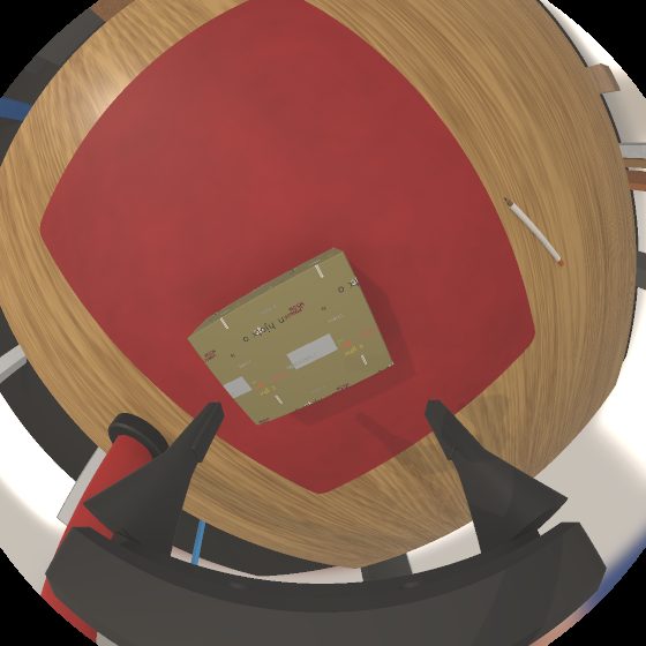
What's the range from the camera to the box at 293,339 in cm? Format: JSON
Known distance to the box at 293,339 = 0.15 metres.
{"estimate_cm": 15}
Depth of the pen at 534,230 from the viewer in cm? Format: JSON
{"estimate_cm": 17.3}
